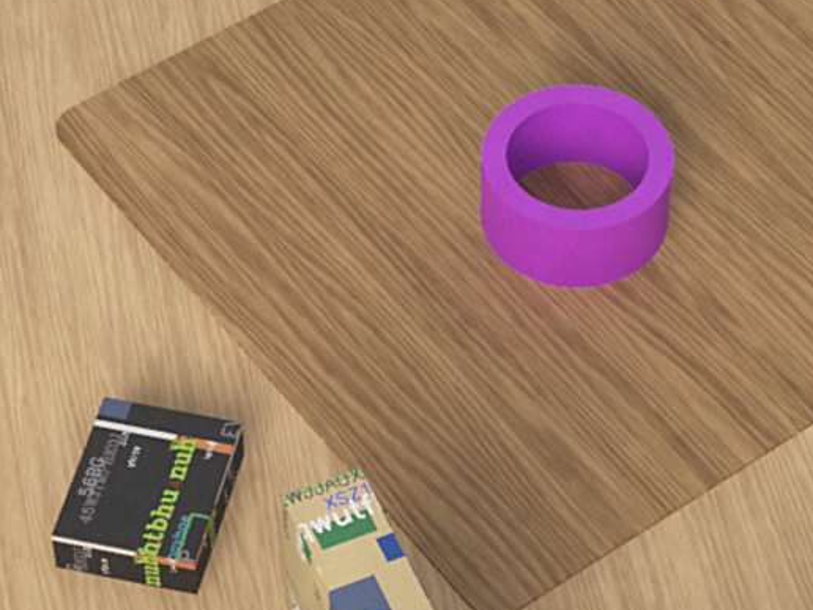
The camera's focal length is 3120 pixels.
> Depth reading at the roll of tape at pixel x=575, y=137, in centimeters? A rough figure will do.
169
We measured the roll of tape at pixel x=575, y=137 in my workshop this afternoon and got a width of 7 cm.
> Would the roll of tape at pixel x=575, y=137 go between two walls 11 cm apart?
Yes
